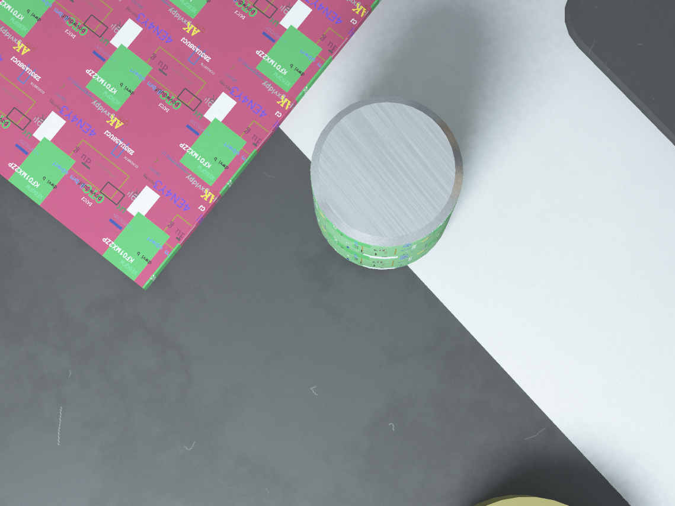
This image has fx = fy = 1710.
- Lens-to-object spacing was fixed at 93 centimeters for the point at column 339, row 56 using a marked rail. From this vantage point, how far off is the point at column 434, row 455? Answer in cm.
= 90.6
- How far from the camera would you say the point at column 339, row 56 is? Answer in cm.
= 93
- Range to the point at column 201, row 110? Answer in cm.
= 91.6
